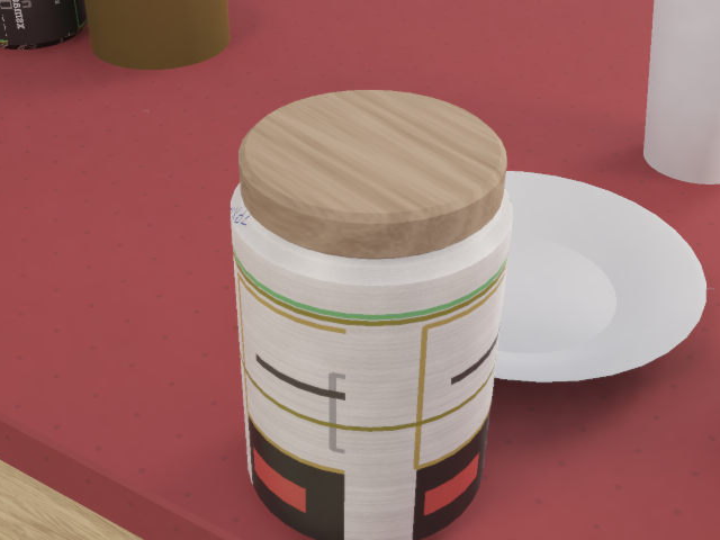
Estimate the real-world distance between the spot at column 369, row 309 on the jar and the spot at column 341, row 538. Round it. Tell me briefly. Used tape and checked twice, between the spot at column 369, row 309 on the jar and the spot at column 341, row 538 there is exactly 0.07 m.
It's 0.07 m, as stated.
